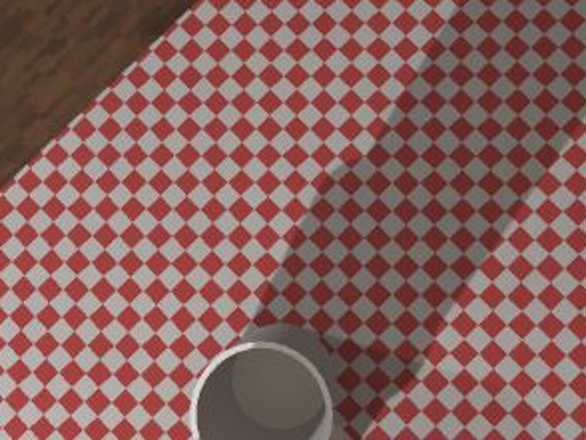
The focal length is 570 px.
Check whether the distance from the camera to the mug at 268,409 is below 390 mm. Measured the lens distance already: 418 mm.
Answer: nope
